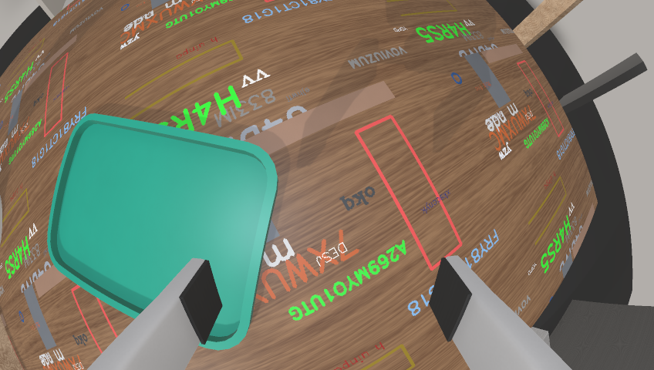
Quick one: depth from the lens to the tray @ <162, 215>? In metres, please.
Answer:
0.144 metres
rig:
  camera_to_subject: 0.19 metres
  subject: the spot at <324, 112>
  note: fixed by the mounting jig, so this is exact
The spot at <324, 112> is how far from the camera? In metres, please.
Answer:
0.19 metres
